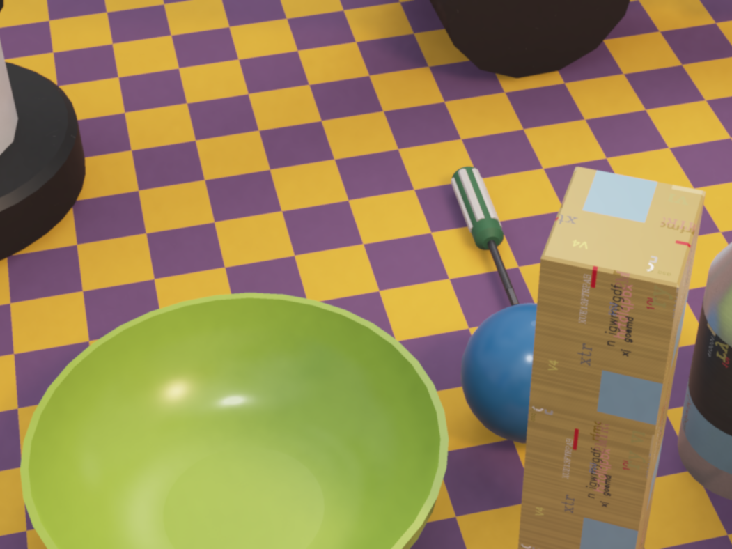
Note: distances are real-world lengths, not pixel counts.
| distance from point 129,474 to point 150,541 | 3.3 centimetres |
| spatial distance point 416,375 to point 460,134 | 21.7 centimetres |
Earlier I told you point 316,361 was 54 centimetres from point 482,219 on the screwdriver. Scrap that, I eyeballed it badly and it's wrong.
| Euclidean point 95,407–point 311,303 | 9.7 centimetres |
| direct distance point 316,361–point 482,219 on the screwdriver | 12.4 centimetres |
